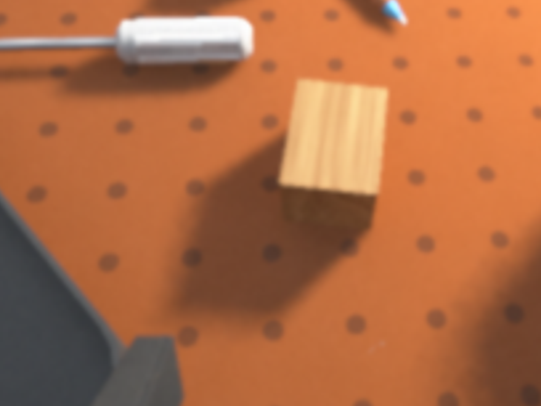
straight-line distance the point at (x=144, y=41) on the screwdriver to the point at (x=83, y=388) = 157 millimetres
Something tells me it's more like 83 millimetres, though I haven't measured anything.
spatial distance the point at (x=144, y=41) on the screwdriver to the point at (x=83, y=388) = 157 millimetres
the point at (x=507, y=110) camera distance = 334 millimetres
